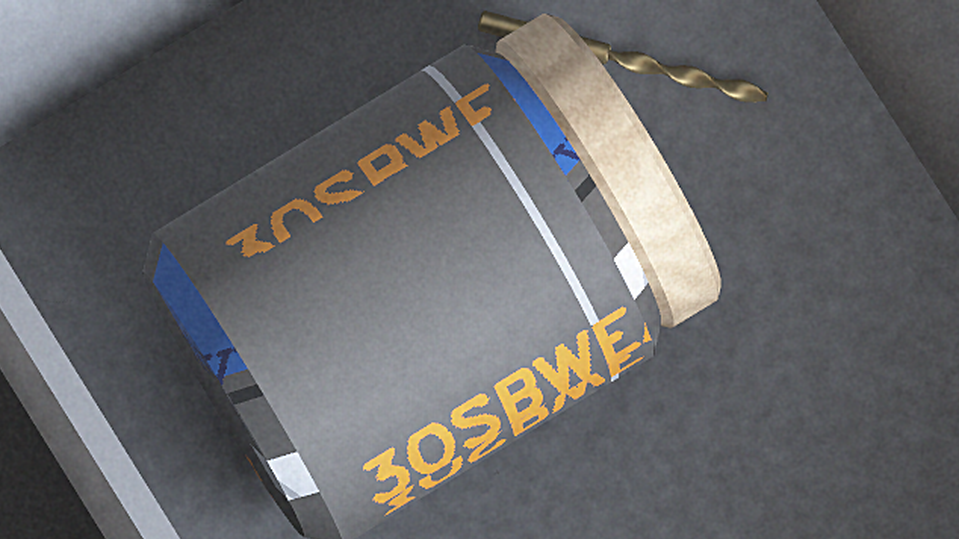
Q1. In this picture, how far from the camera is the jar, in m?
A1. About 1.62 metres

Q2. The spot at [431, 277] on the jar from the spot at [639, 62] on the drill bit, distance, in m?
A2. About 0.11 metres

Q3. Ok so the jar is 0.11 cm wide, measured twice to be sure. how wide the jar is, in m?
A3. That 0.11 cm doesn't fit this picture. I'd estimate 0.11 metres.

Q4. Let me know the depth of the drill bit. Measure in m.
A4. About 1.7 metres

